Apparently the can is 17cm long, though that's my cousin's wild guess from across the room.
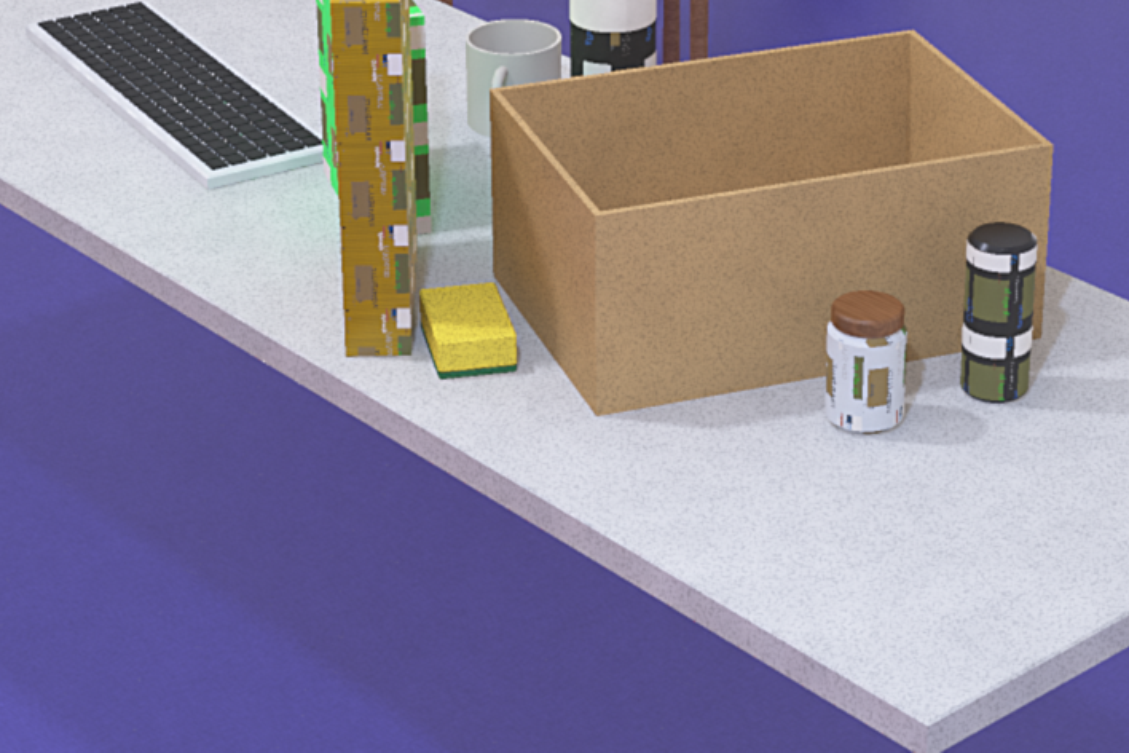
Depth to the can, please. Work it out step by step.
Actual span ≈ 14.1 cm
Edge pixels: (994, 403), (1003, 223)
Span in pixels = √((1003 - 994)² + (403 - 223)²) = 180 px
Focal length ≈ 3090 px
Distance from the camera = focal length × actual span / span in pixels = 3090 × 14.1 / 180 = 242.1 cm
